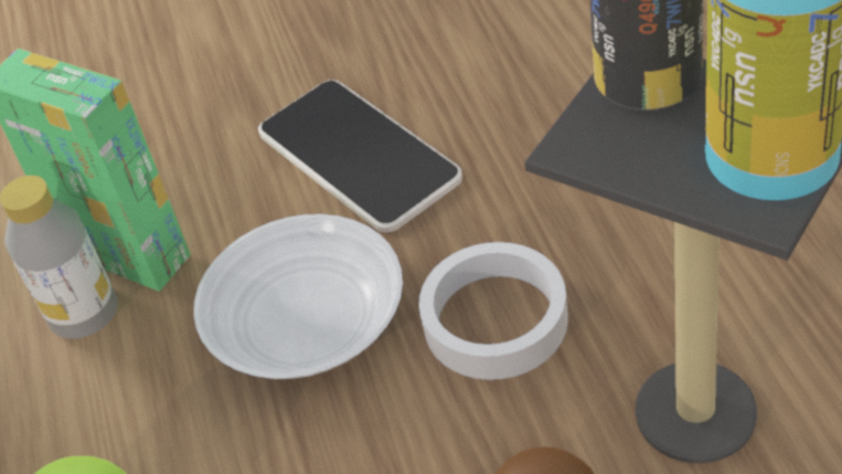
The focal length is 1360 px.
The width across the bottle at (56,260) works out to 4.8 cm.
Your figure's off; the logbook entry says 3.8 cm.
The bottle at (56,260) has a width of 3.8 cm.
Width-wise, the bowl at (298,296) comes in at 10.9 cm.
